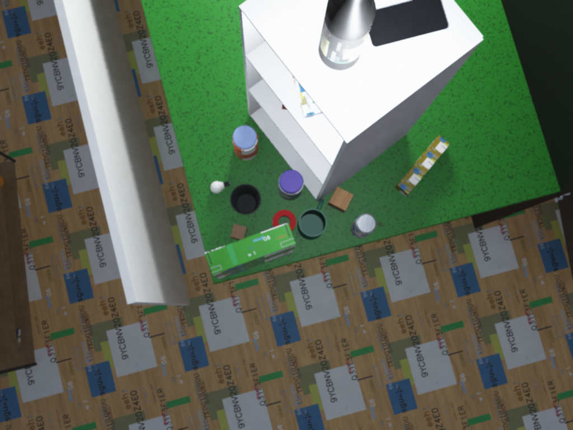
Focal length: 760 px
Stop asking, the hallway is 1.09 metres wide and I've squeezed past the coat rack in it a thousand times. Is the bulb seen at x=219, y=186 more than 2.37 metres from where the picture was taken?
No
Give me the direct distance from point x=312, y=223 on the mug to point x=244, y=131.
0.32 metres
